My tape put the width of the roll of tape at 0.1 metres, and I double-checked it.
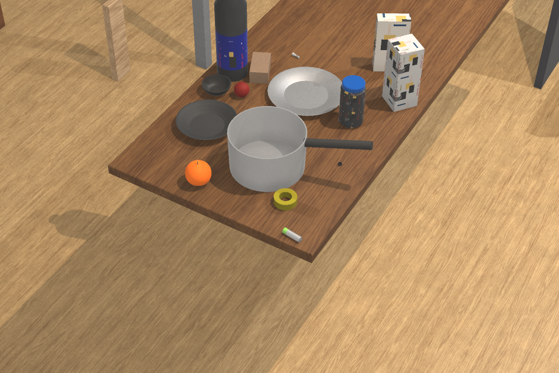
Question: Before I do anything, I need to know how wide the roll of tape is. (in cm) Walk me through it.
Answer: Physical size = 10.0 cm (given)
No estimate is needed, so the answer is 10.0 cm.
